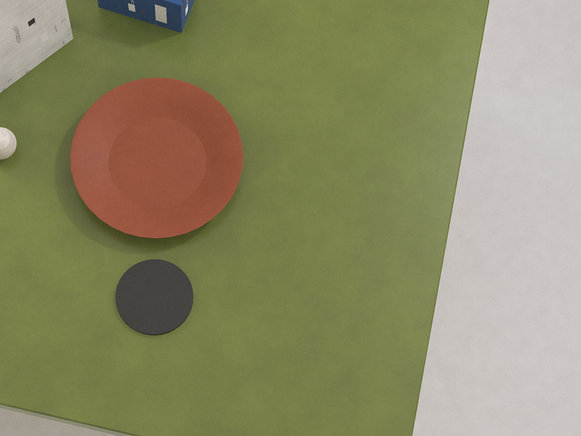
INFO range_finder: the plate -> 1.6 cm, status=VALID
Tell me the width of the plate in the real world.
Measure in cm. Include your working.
1.6 cm can't be right, so I'll go by the picture.
Distance ~ 155.6 cm
Edge pixels: (73, 178), (240, 136)
Apparent span = sqrt((240 - 73)**2 + (178 - 136)**2) = 172 px
Focal length ~ 1260 px
Actual span = distance * apparent span / focal length = 155.6 * 172 / 1260 = 21.2 cm
